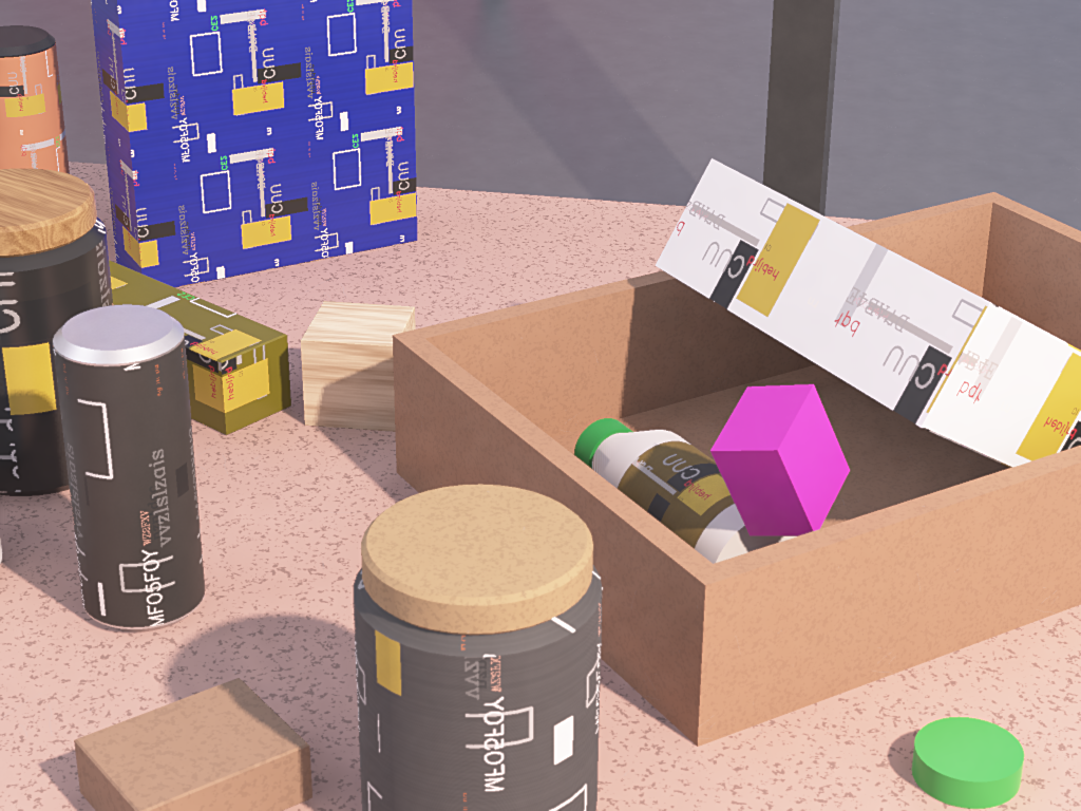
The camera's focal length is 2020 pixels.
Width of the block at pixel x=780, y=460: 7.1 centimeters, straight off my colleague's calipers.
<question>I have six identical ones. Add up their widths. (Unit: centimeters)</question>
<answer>42.6</answer>
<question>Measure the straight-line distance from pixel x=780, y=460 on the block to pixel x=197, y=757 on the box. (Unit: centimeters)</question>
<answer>35</answer>
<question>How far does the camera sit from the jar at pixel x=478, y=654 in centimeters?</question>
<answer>93.1</answer>
